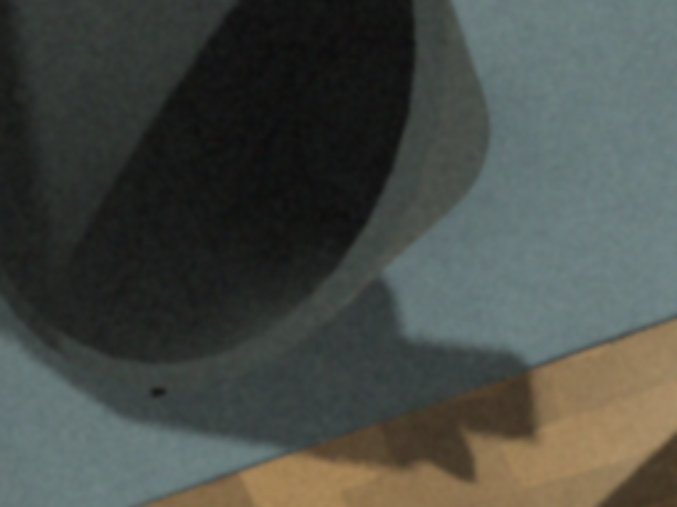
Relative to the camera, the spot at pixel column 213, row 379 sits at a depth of 8cm.
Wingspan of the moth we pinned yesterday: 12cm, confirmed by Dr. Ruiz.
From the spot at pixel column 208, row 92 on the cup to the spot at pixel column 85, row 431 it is 13cm.
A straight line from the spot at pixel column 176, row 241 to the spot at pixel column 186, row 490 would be 11cm long.
